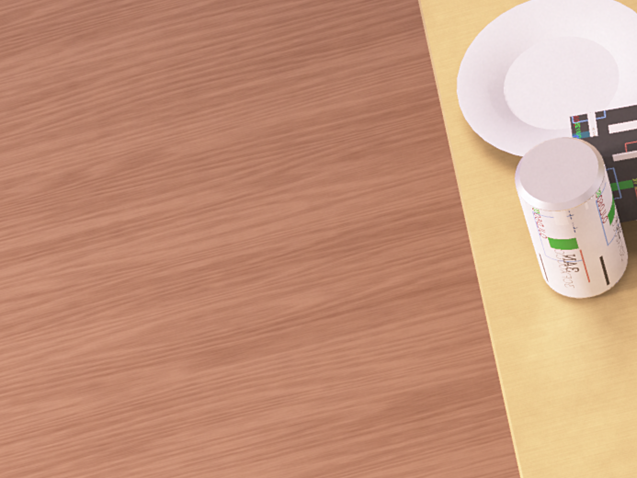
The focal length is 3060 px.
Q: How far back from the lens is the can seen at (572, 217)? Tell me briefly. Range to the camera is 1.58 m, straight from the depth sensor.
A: That's 1.58 m.
